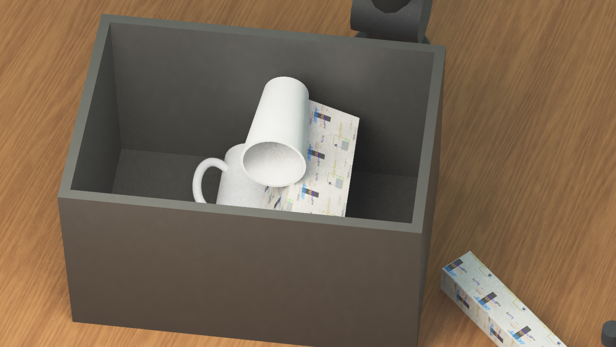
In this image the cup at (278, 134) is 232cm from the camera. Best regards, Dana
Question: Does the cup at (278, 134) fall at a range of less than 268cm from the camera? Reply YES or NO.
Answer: YES.

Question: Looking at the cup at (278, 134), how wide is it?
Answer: Approx. 5cm.

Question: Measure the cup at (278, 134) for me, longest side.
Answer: Approx. 10cm.

